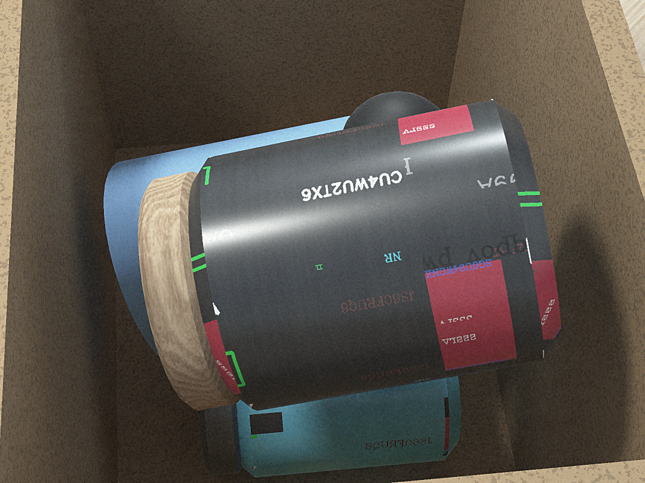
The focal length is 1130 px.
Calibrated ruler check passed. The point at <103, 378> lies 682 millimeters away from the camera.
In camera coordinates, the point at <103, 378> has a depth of 682 millimeters.
